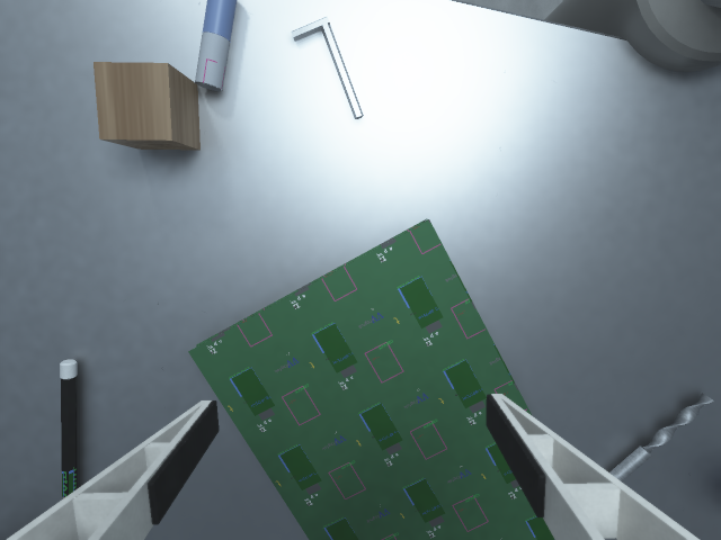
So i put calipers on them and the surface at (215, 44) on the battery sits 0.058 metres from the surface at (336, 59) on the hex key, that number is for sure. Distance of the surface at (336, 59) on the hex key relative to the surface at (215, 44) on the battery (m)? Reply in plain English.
As the crow flies, the surface at (215, 44) on the battery to the surface at (336, 59) on the hex key is 0.058 metres.

